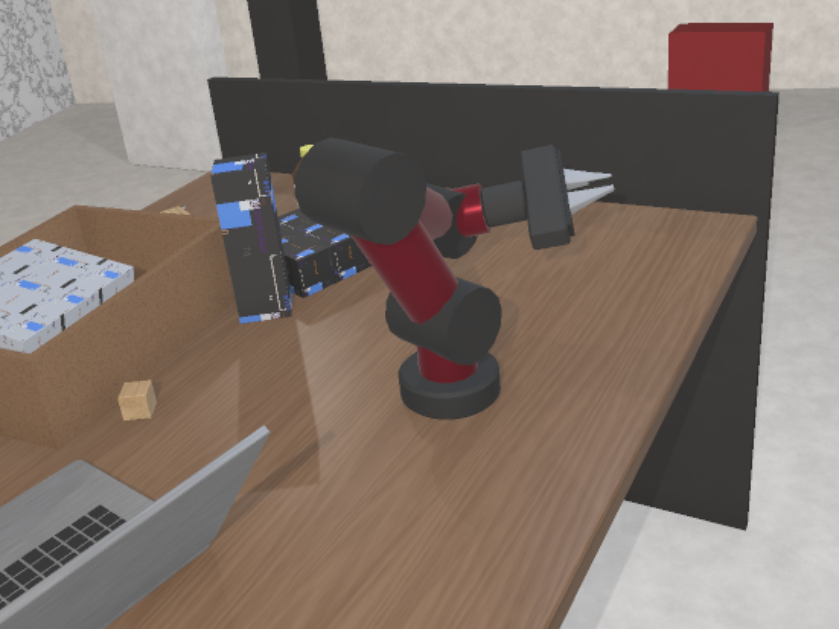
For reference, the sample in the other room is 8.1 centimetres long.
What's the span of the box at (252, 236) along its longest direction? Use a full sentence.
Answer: The longest visible dimension of the box at (252, 236) is 22.7 centimetres.
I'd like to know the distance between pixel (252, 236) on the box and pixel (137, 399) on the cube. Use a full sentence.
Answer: Measured point to point, pixel (252, 236) on the box and pixel (137, 399) on the cube are 27.3 centimetres apart.
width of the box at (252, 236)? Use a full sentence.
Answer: The physical width of the box at (252, 236) comes out to 7.5 centimetres.
